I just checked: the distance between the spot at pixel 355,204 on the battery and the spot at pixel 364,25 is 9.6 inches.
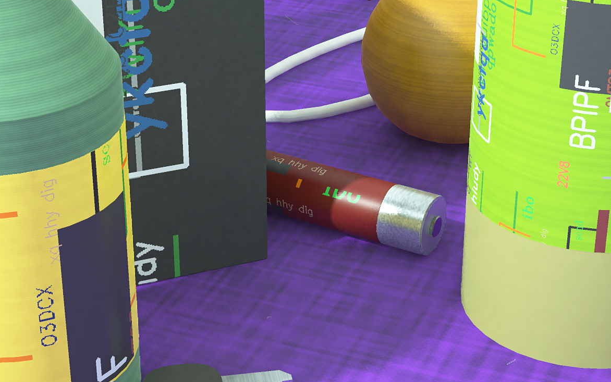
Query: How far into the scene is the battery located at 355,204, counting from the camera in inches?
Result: 22.9 inches.
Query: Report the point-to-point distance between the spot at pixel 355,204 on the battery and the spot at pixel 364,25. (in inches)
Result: 9.6 inches.
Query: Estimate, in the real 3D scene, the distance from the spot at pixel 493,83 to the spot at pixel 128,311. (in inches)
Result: 5.7 inches.
